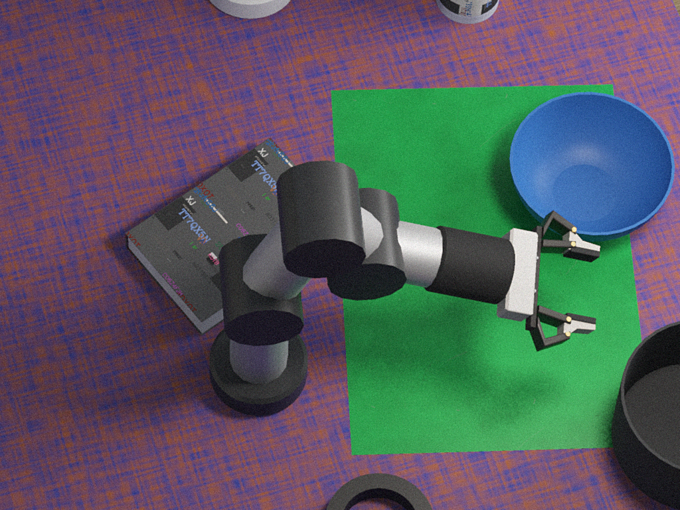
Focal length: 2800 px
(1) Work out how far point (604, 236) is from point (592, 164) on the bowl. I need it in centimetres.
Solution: 13 centimeters
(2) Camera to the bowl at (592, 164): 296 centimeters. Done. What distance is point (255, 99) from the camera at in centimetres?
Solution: 299 centimeters
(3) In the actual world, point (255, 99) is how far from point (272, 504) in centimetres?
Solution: 47 centimeters
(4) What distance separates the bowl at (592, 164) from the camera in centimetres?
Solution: 296 centimeters
